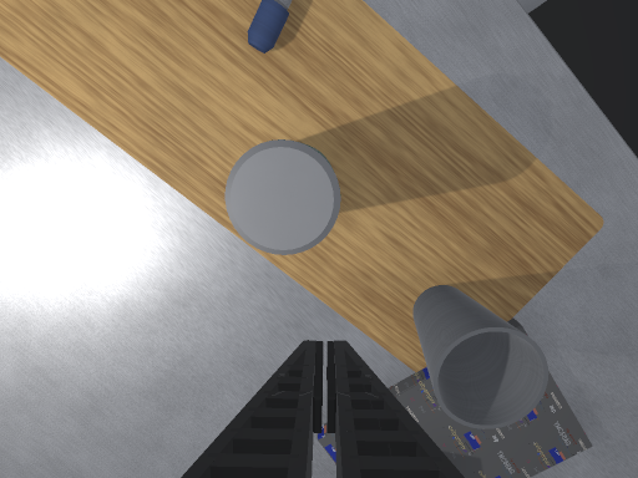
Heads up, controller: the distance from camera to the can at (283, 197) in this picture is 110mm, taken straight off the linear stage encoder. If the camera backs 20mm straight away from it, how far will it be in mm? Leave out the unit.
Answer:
130
